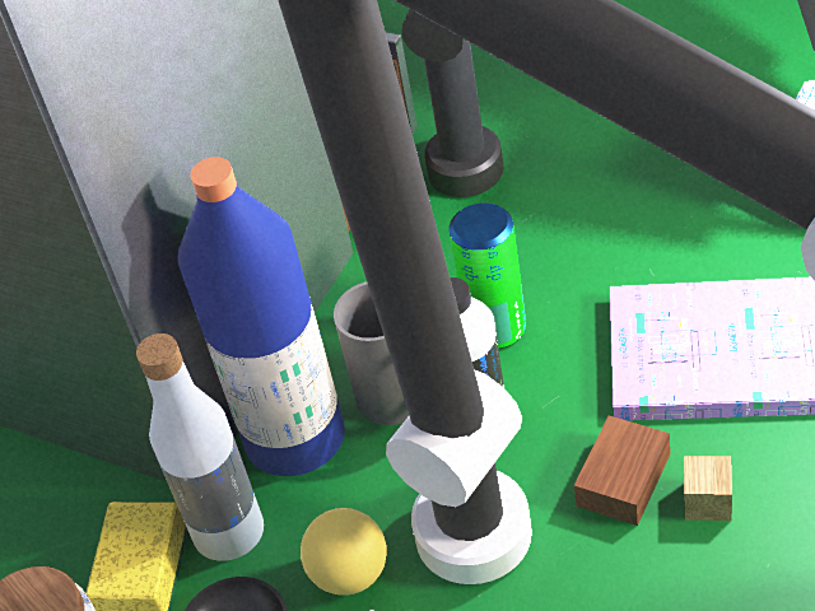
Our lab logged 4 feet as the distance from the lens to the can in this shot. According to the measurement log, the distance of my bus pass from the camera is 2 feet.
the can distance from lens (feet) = 4
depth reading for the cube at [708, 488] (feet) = 4
